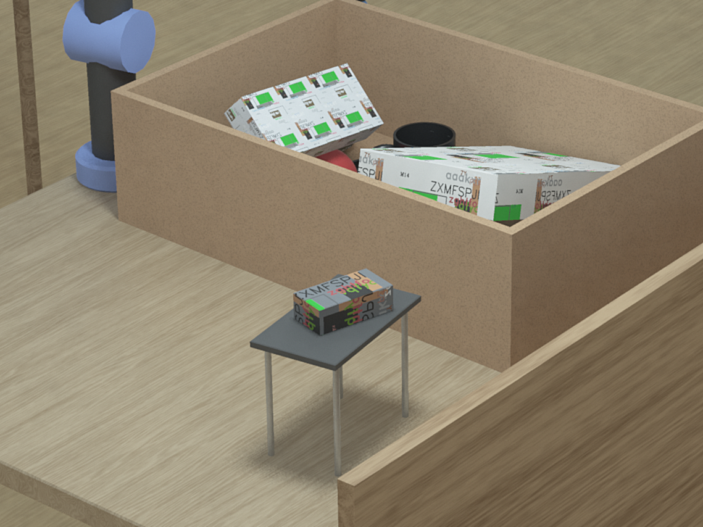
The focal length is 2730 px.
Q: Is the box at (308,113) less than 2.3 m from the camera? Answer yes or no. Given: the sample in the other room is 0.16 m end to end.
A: No.
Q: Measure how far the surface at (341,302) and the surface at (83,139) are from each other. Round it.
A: The surface at (341,302) and the surface at (83,139) are 2.5 m apart.
